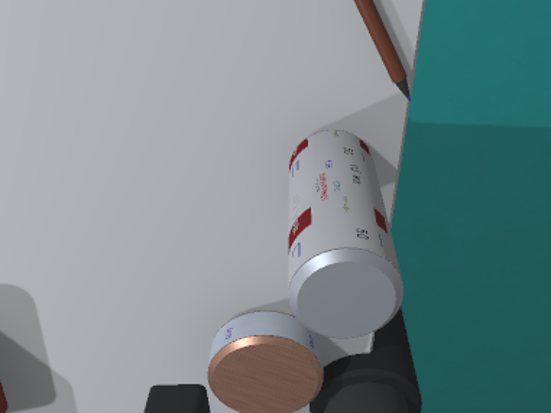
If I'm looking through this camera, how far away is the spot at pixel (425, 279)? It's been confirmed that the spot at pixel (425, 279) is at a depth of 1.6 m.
No need to estimate: it's 1.6 m.
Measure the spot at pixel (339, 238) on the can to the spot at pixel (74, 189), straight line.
I get 0.215 m.
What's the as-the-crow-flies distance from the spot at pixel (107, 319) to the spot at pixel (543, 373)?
I get 1.628 m.
